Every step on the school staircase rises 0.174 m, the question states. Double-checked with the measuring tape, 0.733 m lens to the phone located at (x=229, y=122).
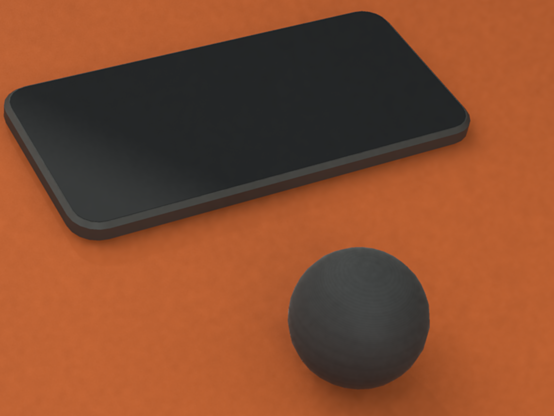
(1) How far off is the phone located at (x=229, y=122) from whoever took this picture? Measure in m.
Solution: 0.733
